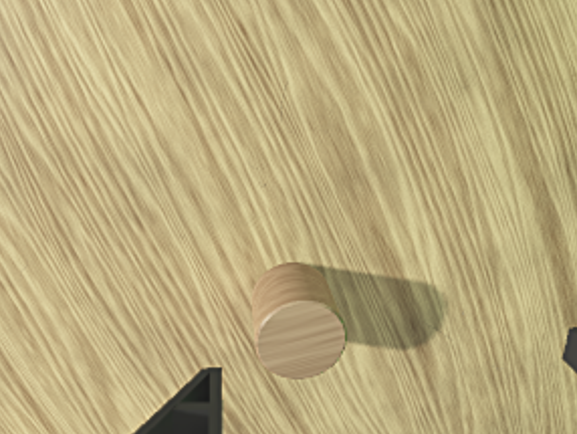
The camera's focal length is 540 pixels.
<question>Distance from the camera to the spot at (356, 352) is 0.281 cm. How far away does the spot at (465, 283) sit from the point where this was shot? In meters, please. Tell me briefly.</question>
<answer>Roughly 0.276 m from the viewpoint.</answer>
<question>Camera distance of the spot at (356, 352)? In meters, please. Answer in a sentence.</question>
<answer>Roughly 0.281 m. The 0.281 cm figure must have the wrong number or unit.</answer>
